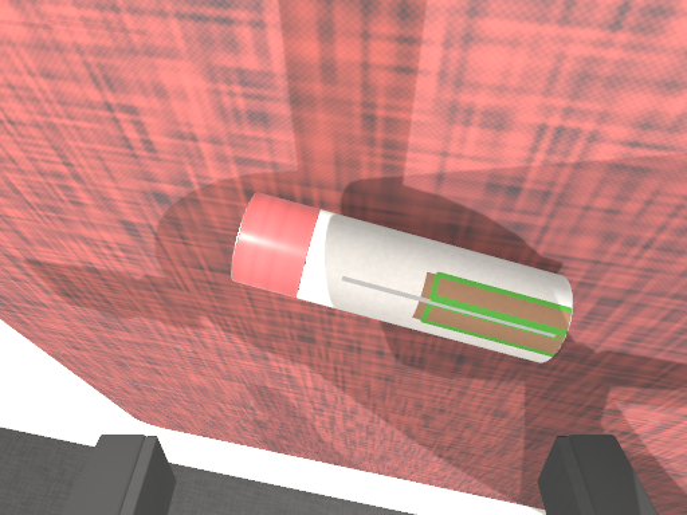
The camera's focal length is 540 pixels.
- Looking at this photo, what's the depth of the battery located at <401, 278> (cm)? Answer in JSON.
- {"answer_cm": 7.7}
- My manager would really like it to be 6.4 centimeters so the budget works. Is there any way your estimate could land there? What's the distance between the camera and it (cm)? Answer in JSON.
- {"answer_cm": 7.7}
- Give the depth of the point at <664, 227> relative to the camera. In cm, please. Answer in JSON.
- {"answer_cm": 7.2}
